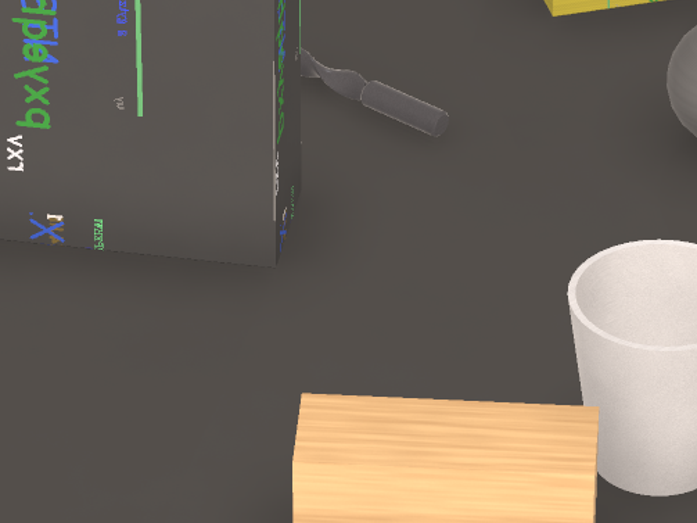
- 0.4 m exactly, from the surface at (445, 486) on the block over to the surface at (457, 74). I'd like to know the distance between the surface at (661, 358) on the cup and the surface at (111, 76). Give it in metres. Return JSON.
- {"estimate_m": 0.32}
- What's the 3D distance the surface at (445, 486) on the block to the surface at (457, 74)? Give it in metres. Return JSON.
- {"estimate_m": 0.4}
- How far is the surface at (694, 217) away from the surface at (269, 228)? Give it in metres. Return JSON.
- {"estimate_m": 0.21}
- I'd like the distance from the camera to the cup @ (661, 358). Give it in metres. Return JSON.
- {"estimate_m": 2.51}
